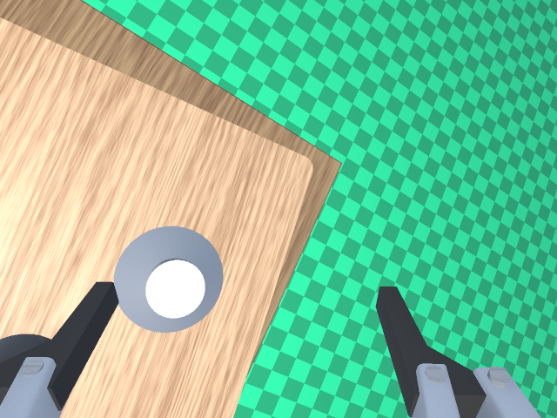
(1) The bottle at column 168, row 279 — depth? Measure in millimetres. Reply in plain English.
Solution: Estimated at 189 mm.
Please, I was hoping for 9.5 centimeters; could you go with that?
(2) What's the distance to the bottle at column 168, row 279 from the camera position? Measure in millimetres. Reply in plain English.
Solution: Its depth is about 189 mm.
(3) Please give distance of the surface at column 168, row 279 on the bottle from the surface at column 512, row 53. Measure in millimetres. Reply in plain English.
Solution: I get 1731 mm.
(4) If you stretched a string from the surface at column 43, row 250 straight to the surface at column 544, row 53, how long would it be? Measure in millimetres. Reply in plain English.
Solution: Around 1905 mm, point to point.
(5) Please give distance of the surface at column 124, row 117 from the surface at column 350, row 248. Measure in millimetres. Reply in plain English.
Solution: That's roughly 932 mm.
